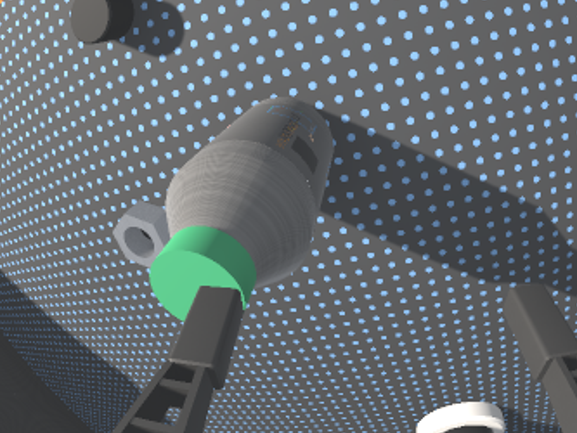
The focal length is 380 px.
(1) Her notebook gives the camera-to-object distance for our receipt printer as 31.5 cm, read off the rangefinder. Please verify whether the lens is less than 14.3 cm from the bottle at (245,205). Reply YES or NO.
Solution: YES
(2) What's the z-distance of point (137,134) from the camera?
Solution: 23 cm
